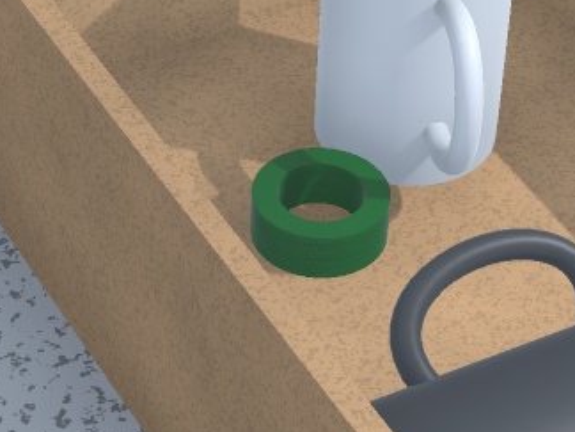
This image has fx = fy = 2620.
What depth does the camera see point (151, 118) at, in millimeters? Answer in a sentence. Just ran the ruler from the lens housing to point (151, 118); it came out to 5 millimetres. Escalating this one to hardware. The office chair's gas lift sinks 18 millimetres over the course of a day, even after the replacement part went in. That 5 millimetres doesn't fit this picture. I'd estimate 1006 millimetres.
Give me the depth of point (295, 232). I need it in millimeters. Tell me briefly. About 930 millimetres from the camera.
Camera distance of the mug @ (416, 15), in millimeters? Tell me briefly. Somewhere near 929 millimetres.
